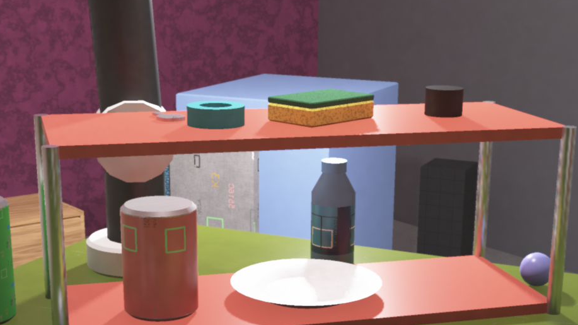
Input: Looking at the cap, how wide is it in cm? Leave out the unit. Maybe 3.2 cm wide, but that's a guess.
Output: 4
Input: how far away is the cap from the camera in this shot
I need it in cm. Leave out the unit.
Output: 105.7
